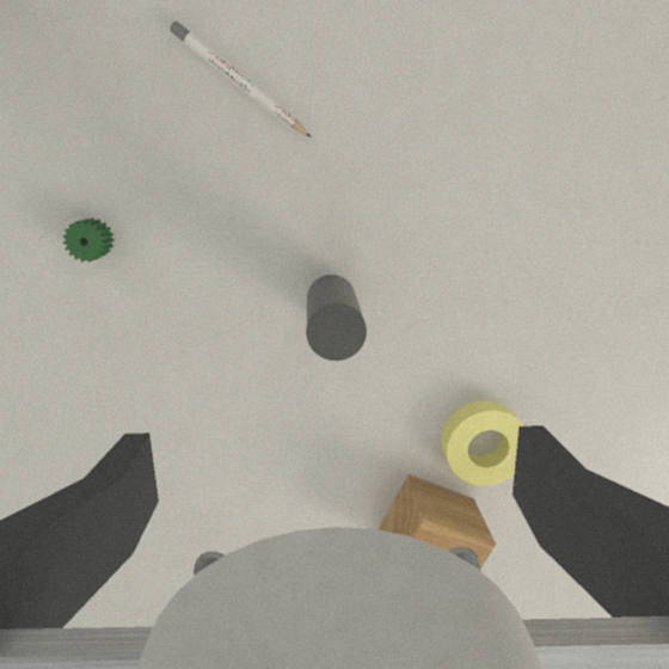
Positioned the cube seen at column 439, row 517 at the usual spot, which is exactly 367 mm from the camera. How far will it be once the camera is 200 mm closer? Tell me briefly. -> That would be 167 mm.
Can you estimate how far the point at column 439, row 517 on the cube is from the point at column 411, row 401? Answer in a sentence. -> The direct distance between the point at column 439, row 517 on the cube and the point at column 411, row 401 works out to 78 mm.
